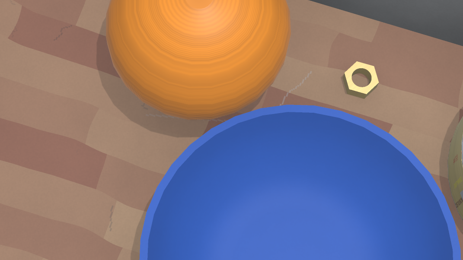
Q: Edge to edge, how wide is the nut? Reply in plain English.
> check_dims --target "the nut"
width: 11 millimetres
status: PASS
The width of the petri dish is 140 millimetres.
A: 11 millimetres wide.
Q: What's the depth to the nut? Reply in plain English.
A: Depth: 381 millimetres.
